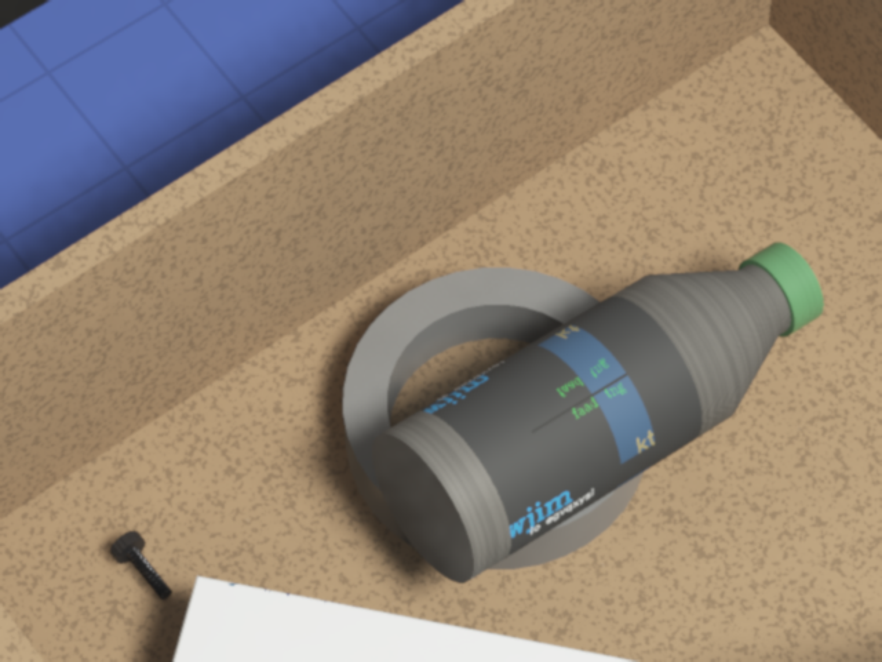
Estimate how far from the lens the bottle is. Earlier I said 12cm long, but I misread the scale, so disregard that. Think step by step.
Real size ≈ 16.4 cm
Endpoints: (399, 523), (811, 270)
Size in pixels = sqrt((811 - 399)^2 + (523 - 270)^2) = 483 px
Focal length ≈ 3520 px
Distance = focal length * real size / size in pixels = 3520 * 16.4 / 483 = 119.5 cm
